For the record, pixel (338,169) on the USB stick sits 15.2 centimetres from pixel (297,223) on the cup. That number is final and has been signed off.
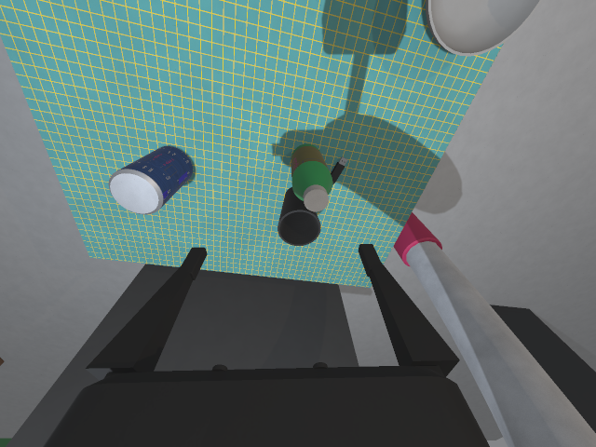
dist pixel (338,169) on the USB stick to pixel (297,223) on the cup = 15.2 centimetres
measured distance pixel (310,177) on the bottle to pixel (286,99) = 19.3 centimetres
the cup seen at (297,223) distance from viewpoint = 50.8 centimetres
